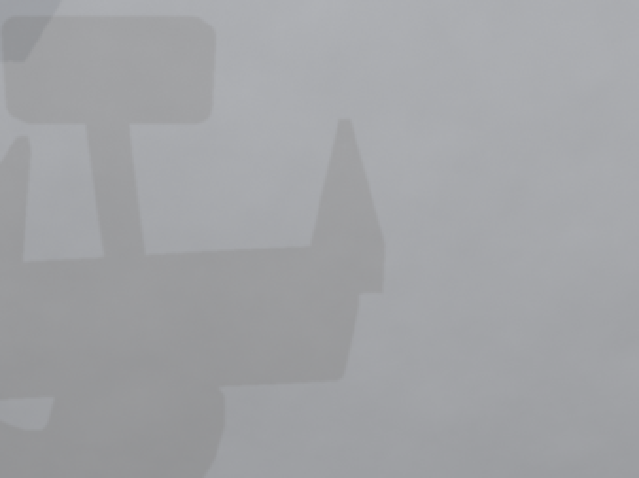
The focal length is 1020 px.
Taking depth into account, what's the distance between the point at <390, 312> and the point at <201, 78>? 14.8 cm
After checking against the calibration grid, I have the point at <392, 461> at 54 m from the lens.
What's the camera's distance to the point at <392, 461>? That 54 m doesn't fit this picture. I'd estimate 53.5 cm.
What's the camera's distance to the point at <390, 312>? 46.8 cm
